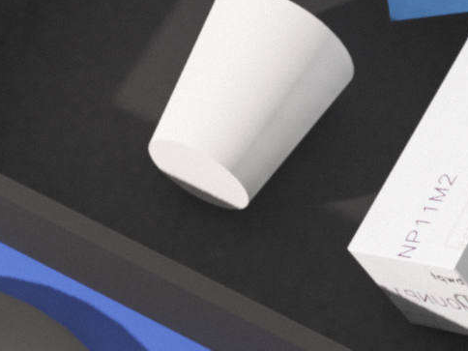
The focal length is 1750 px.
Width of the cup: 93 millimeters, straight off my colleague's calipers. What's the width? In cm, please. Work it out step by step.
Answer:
Actual size = 9.3 cm (as stated)
So the width is 9.3 cm.
